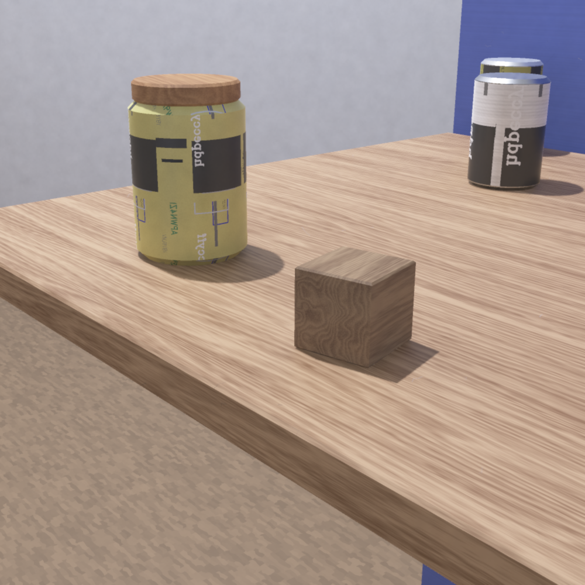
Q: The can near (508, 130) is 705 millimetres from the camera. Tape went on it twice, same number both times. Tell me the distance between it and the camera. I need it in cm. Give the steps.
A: Distance from the camera = 70.5 cm, as given
There's nothing to calculate: the depth is 70.5 cm.
